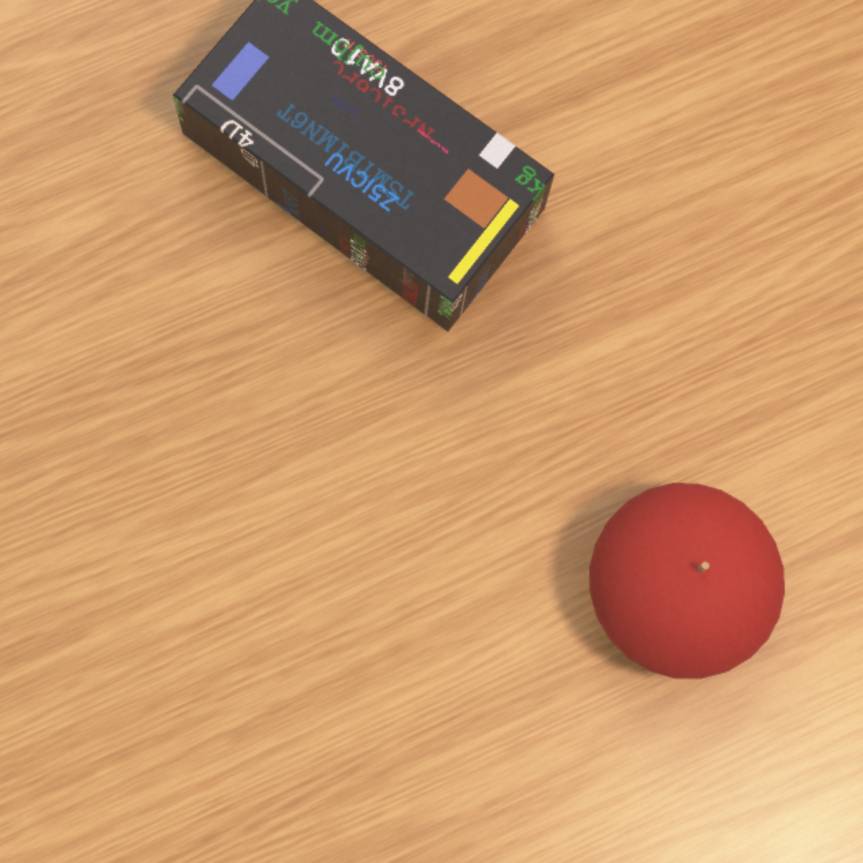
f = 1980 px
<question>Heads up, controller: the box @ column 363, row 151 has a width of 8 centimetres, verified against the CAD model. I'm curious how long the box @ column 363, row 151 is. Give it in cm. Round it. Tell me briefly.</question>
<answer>15 centimetres end to end.</answer>
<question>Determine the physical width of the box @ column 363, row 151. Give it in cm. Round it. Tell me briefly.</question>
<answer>8 centimetres</answer>
